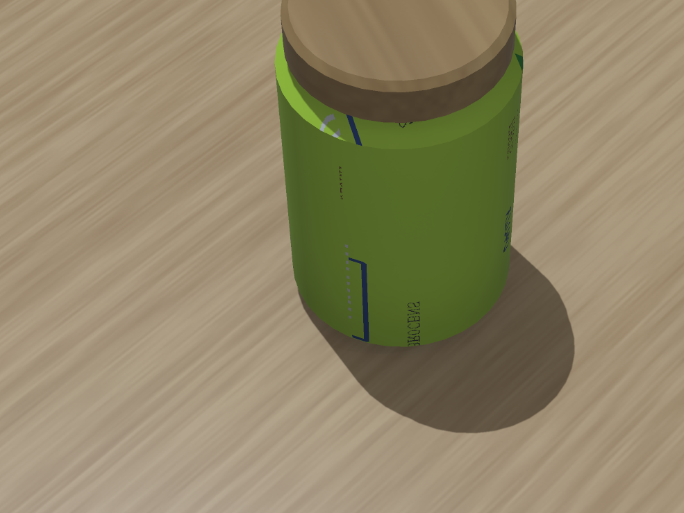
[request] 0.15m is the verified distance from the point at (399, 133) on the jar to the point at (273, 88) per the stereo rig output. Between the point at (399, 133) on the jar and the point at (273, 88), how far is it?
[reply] 0.15m
